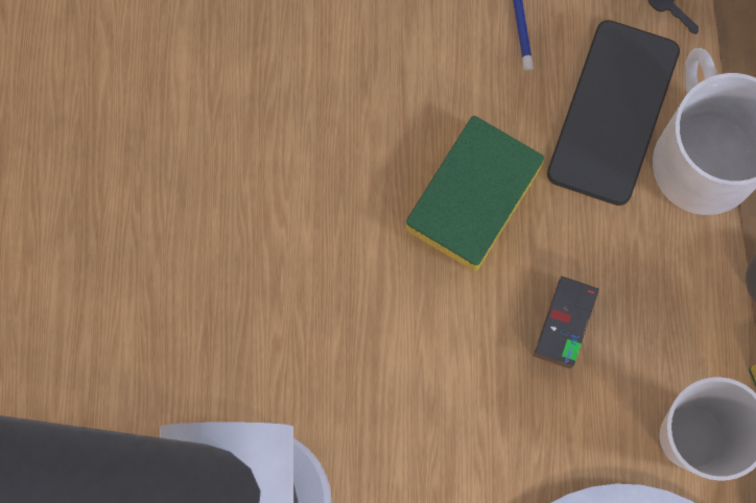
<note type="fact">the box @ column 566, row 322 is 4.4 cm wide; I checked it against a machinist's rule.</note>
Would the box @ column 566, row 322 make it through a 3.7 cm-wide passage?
no
